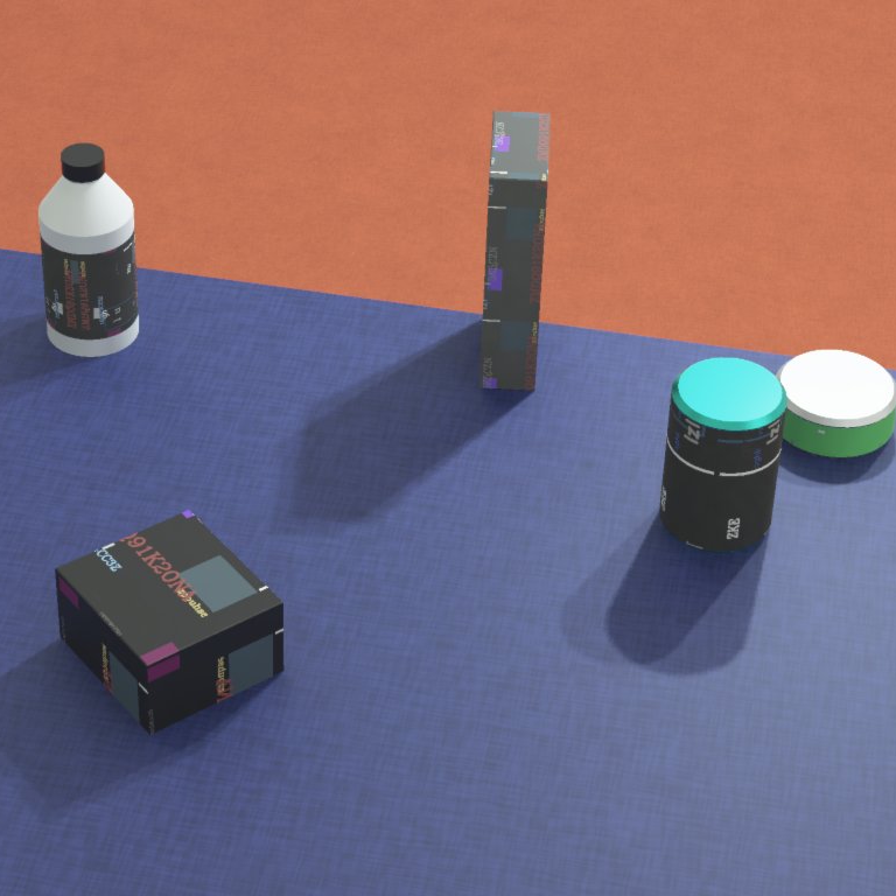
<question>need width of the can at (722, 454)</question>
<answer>Looks like 7 centimeters.</answer>
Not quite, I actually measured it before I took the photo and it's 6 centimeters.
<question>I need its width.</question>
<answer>6 centimeters wide.</answer>
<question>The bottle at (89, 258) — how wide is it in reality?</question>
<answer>5 centimeters</answer>
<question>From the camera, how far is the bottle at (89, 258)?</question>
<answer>Depth: 161 centimeters.</answer>
